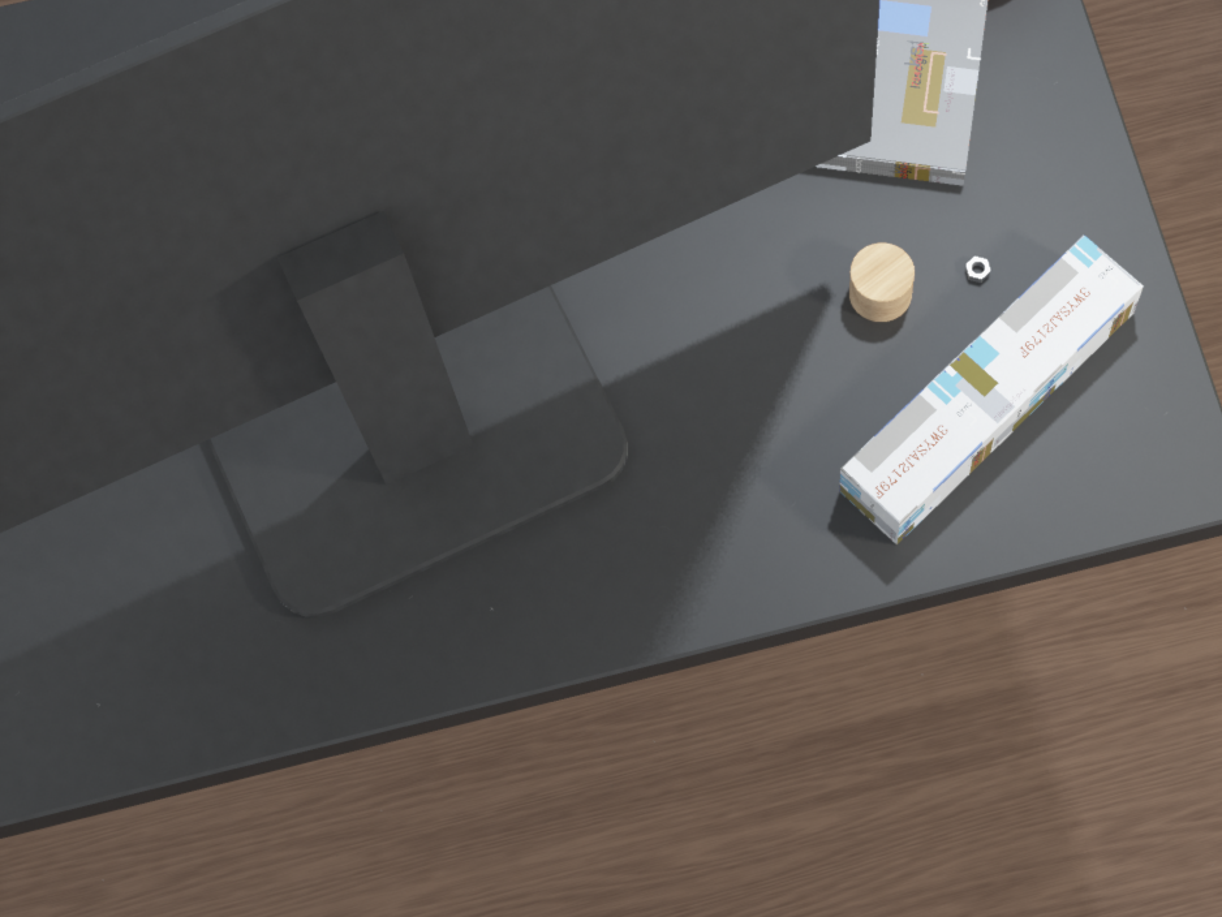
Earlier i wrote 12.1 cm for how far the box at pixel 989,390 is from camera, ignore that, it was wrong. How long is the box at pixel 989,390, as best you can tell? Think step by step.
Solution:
Depth ≈ 139.5 cm
Edge pixels: (862, 512), (1117, 263)
Apparent size = √((1117 - 862)² + (512 - 263)²) = 356 px
Focal length ≈ 2420 px
Real size = depth · apparent size / focal length = 139.5 · 356 / 2420 = 20.5 cm
